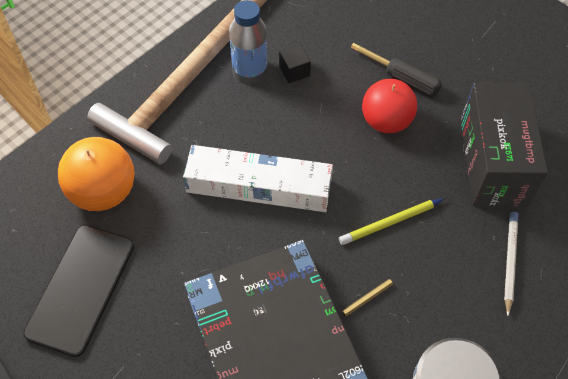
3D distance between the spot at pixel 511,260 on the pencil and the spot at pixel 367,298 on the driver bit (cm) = 16.8
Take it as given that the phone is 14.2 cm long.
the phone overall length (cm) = 14.2
